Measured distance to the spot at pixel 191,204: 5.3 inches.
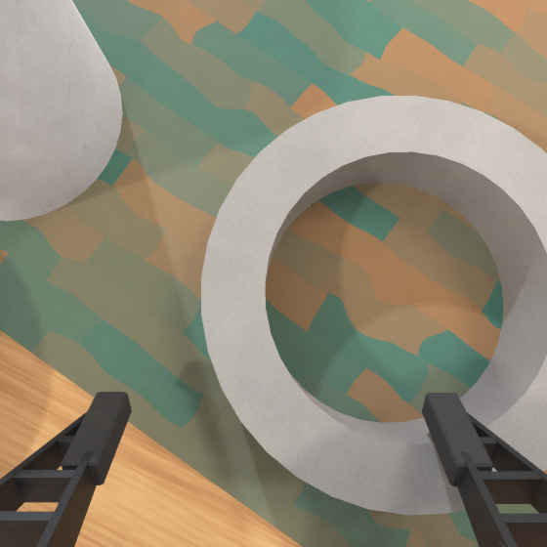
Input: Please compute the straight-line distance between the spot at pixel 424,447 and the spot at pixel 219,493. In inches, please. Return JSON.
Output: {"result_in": 2.4}
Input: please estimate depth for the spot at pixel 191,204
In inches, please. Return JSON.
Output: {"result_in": 5.3}
